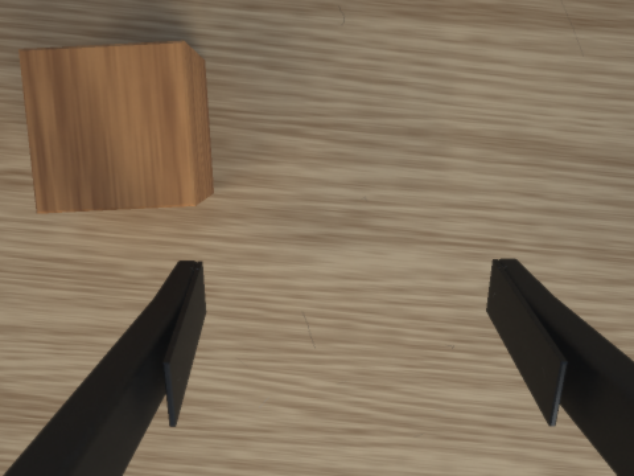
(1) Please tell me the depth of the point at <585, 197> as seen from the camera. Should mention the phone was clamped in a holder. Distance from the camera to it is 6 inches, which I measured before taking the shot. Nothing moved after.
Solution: 6 inches.
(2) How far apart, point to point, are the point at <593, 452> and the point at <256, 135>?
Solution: ~5 inches.
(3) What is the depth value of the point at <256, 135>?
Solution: ~6 inches.
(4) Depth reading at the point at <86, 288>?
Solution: ~6 inches.
